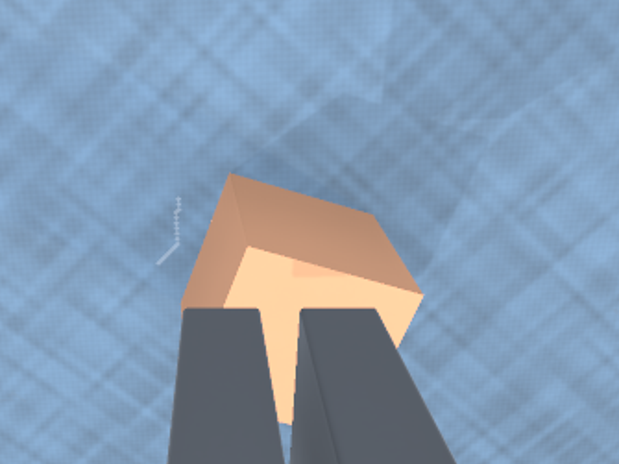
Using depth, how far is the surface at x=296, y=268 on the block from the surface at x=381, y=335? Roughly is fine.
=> ~3 centimetres
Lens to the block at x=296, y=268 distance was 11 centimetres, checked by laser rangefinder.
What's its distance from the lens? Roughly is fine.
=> 11 centimetres
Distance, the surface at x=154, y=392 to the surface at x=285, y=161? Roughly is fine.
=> ~5 centimetres
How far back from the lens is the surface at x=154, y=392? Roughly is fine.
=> ~15 centimetres
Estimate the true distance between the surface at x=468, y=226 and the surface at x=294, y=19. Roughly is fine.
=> ~5 centimetres
